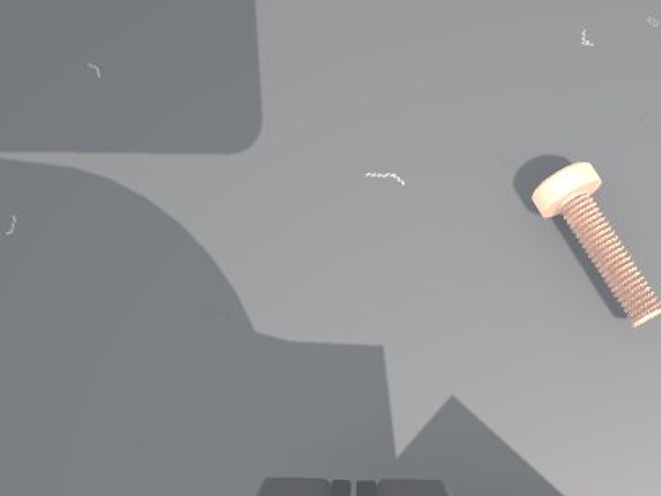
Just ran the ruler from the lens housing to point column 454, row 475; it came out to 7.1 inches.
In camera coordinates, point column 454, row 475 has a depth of 7.1 inches.
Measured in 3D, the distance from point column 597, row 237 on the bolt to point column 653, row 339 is 1 inch.
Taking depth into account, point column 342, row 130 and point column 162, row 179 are 1.8 inches apart.
